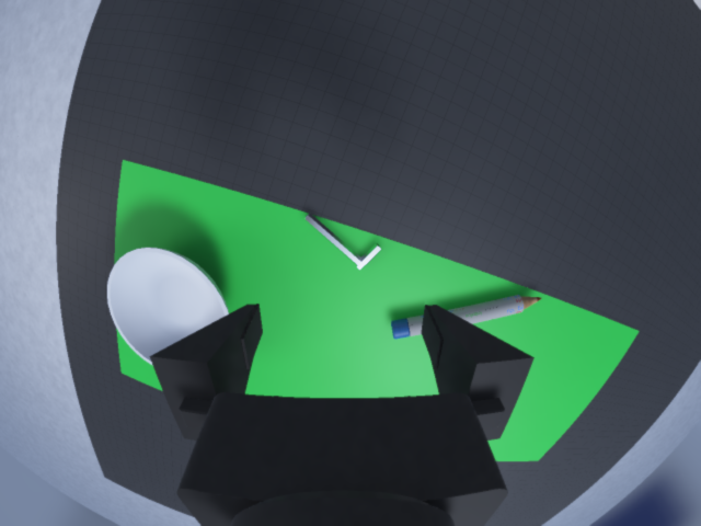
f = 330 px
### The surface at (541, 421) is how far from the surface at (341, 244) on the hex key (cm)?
Looks like 30.6 cm.

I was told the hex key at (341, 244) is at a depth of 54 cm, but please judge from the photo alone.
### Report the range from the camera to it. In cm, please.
Estimated at 21.3 cm.

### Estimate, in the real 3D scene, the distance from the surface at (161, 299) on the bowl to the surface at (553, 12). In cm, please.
They're about 37.2 cm apart.

